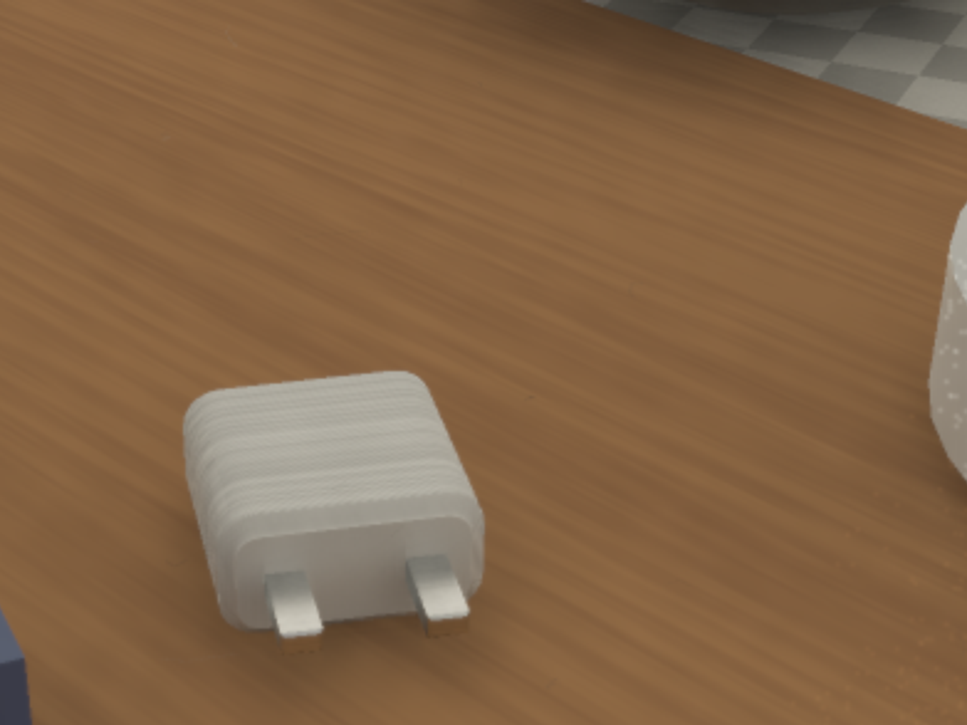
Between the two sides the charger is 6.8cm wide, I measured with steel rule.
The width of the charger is 6.8cm.
